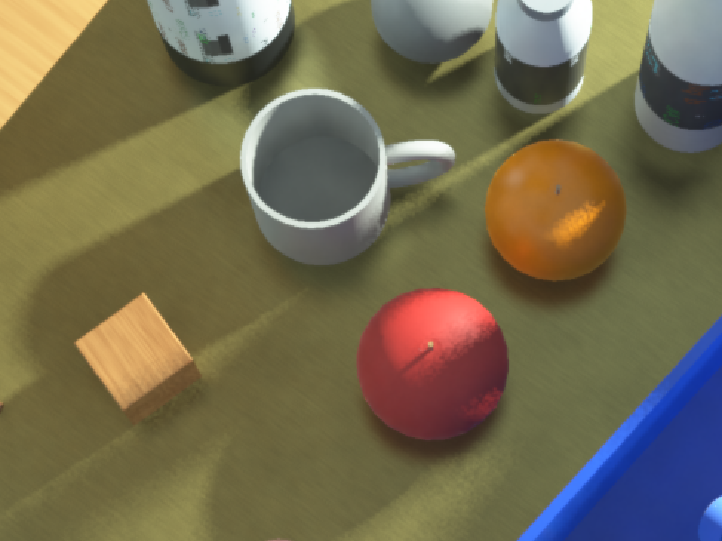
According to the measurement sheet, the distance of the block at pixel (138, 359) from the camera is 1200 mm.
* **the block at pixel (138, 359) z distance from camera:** 1200 mm.
